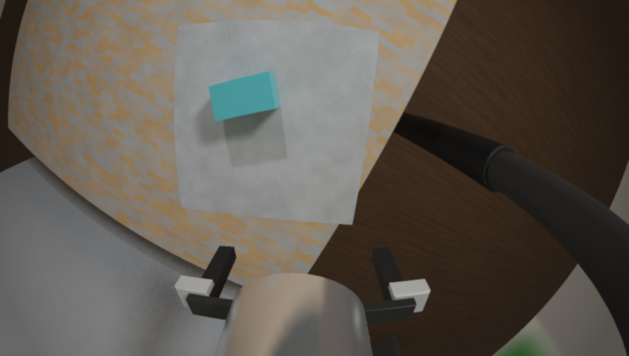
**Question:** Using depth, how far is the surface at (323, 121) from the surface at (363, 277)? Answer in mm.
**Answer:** 1542 mm

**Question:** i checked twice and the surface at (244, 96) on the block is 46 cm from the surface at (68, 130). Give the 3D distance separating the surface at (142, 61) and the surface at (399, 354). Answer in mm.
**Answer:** Straight line: 2563 mm.

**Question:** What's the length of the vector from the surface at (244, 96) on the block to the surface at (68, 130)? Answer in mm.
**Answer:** The answer is 460 mm.

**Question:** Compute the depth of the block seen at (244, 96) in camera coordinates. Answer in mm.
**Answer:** The depth is 276 mm.

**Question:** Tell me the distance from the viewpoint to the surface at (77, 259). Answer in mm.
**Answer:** 372 mm.

